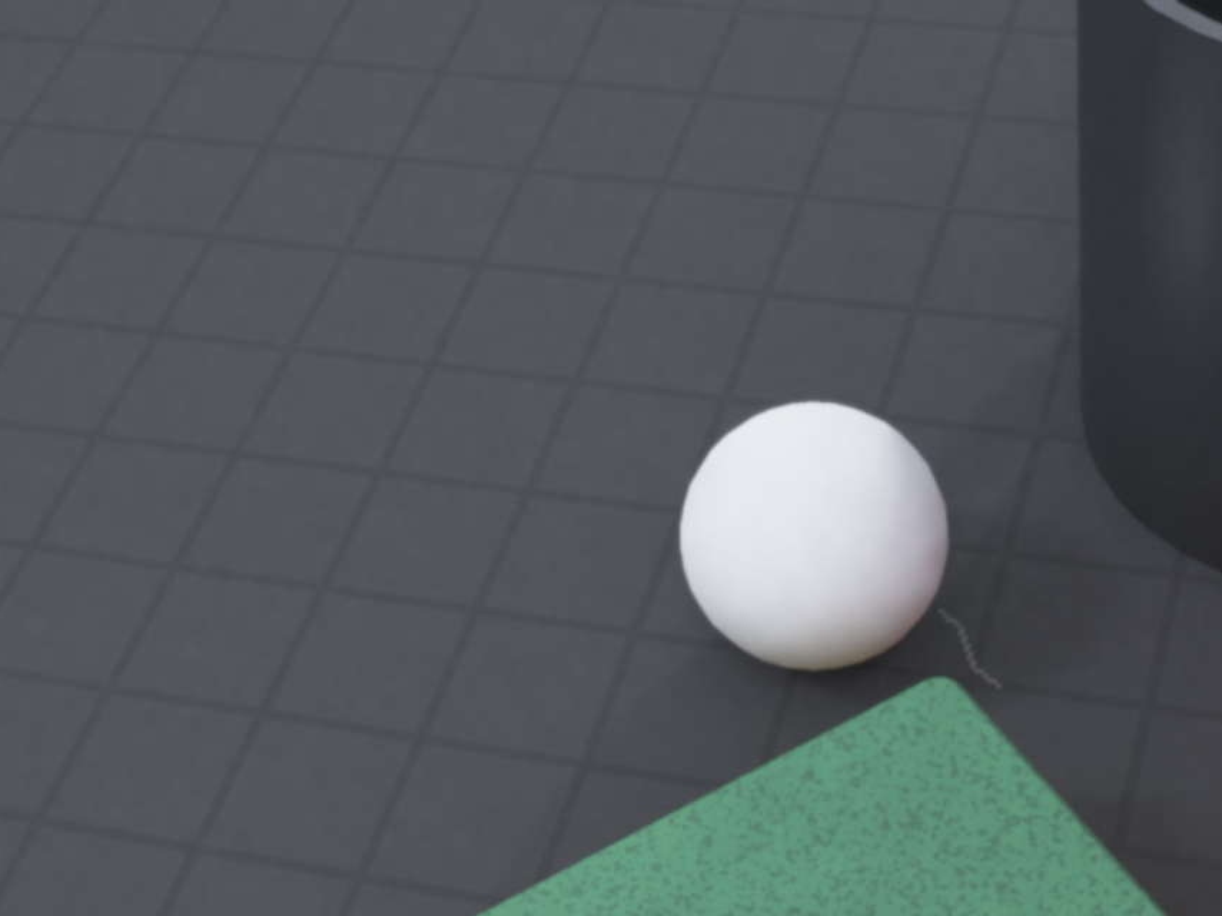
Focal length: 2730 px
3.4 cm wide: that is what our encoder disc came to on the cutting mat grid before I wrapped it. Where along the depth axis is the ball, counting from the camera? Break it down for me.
True size ≈ 3.9 cm
Opposite edges: (720, 630), (908, 443)
Size in pixels = sqrt((908 - 720)^2 + (630 - 443)^2) = 265 px
Distance from the camera = focal length * true size / size in pixels = 2730 * 3.9 / 265 = 40.2 cm
